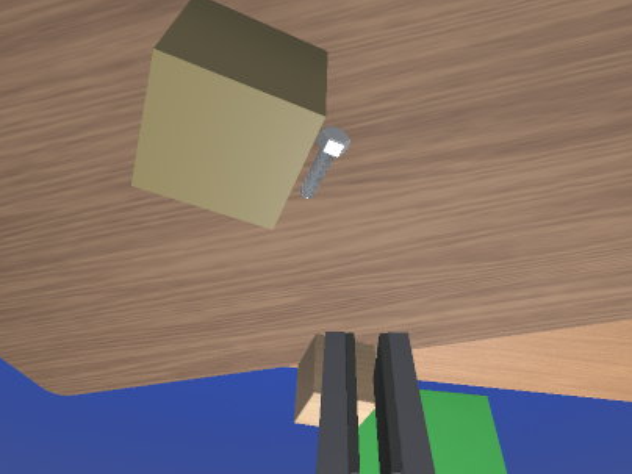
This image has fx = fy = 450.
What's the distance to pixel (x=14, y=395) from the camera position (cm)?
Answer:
213.9 centimeters
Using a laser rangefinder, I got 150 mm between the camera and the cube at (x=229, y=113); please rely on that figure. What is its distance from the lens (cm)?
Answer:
15 centimeters
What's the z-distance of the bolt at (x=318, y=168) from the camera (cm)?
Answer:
21.9 centimeters
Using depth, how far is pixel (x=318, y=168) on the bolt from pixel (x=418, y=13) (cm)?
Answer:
7.9 centimeters
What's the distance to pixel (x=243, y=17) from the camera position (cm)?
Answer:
17.8 centimeters
